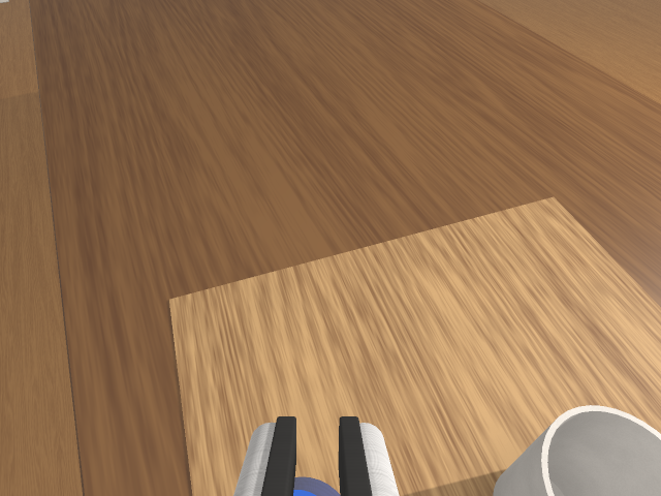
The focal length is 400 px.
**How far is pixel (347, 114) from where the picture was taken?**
22.3 in.

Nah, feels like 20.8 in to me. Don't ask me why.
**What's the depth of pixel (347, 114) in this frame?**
22.3 in.

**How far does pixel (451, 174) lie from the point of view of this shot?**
19.4 in.

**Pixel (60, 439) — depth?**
34.4 in.

